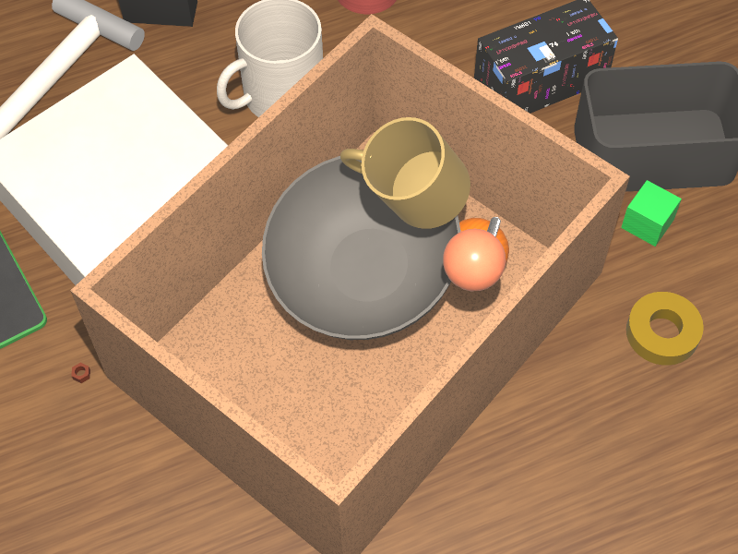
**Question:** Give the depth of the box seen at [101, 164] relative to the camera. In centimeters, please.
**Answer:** Approx. 127.4cm

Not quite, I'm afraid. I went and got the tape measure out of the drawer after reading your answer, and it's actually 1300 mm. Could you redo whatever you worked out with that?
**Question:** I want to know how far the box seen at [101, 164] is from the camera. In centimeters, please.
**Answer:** 130cm

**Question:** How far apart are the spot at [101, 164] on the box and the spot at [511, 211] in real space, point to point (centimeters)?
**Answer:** Approx. 42.2cm

